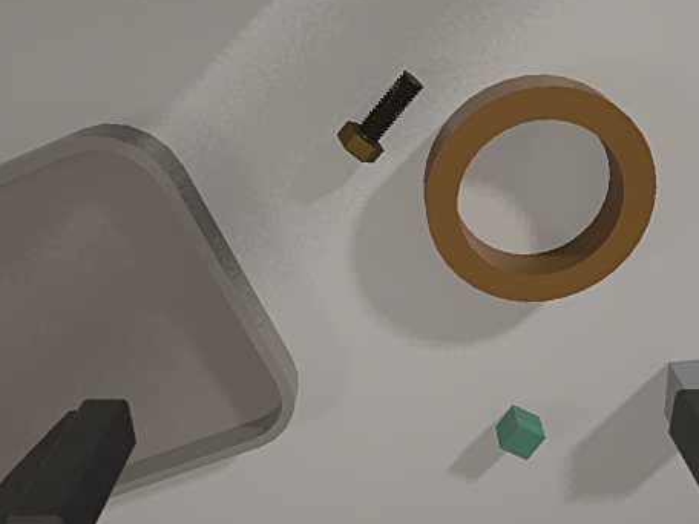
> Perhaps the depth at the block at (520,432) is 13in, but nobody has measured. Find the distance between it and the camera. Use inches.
I'd estimate 15.1in.
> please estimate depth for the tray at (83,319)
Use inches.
15.1in from the camera.
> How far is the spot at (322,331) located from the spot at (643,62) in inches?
My estimate is 8.2in.
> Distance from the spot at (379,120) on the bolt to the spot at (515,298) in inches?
roughly 4.2in
